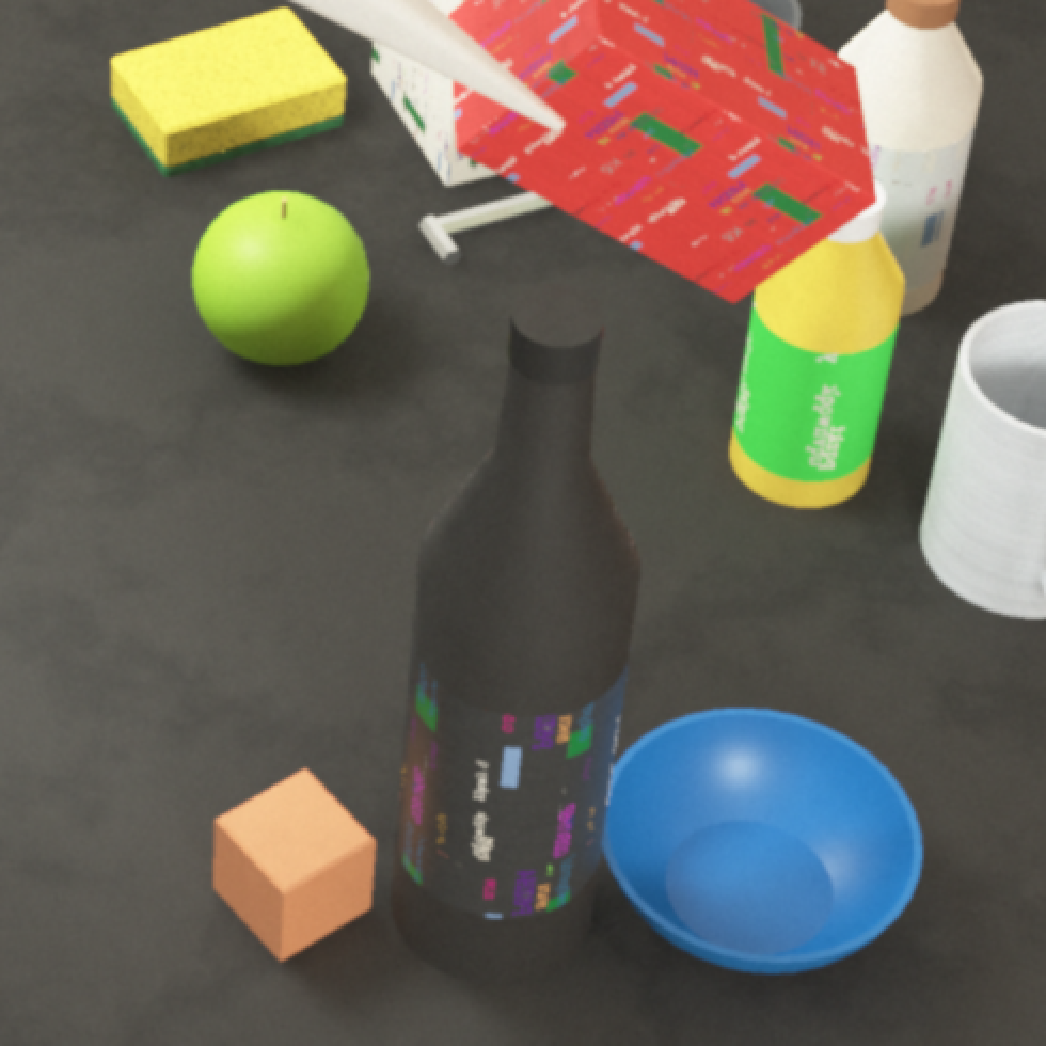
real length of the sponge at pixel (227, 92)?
It comes to about 0.3 feet.

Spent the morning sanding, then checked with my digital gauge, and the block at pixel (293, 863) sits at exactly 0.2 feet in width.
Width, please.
0.2 feet

